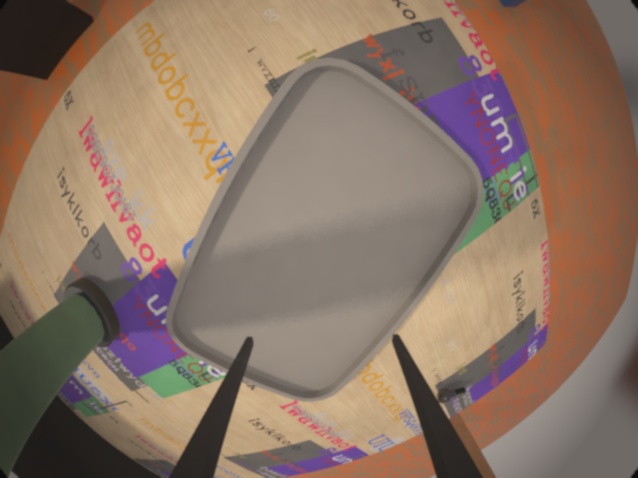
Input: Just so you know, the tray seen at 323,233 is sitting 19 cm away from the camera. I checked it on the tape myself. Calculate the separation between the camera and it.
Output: 19 cm
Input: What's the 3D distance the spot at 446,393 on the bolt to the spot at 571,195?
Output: about 193.8 cm
